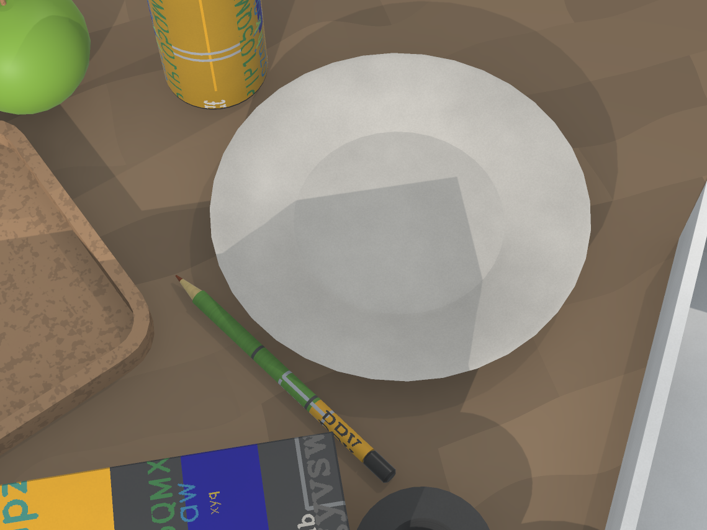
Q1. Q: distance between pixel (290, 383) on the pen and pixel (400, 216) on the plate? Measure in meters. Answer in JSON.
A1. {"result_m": 0.1}

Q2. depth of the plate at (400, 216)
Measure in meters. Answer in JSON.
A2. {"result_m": 0.569}

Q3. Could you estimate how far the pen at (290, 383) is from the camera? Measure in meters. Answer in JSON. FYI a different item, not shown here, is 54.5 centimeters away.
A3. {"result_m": 0.525}

